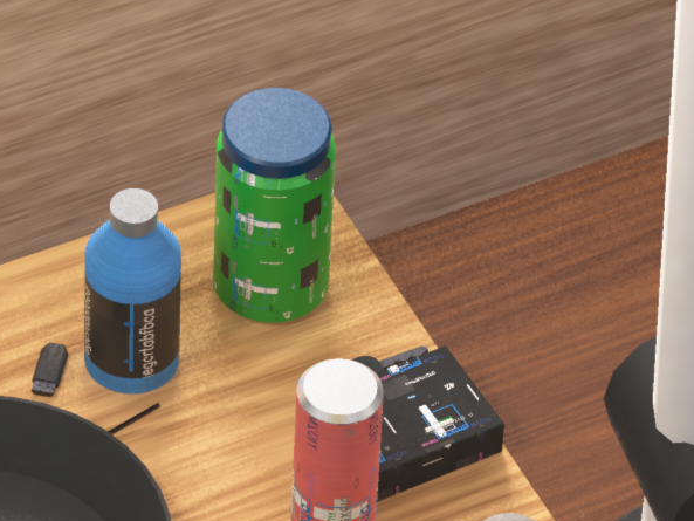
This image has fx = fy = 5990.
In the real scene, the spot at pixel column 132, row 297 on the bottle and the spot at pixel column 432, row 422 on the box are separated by 0.2 m, point to point.
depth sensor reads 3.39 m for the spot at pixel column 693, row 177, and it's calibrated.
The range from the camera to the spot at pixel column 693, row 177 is 3.39 m.
